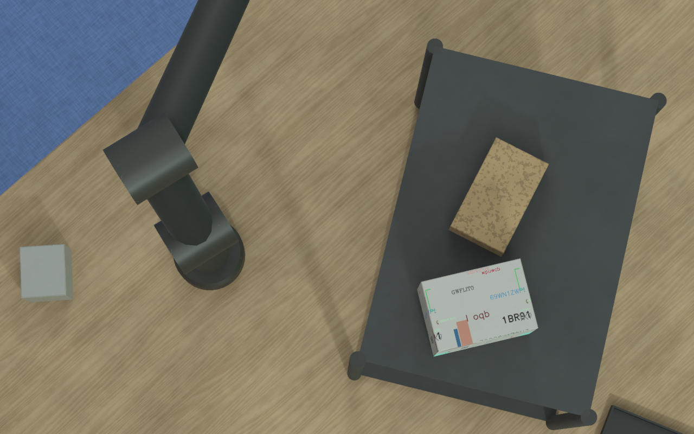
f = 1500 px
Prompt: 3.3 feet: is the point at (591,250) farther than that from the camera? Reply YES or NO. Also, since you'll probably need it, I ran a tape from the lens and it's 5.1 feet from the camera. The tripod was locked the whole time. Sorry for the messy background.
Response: YES.

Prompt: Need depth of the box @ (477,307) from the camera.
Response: About 4.8 feet.

